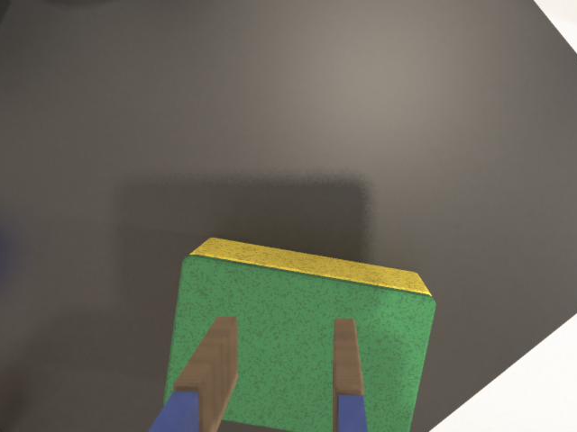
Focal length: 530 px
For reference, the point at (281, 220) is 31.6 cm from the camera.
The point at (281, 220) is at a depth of 31.6 cm.
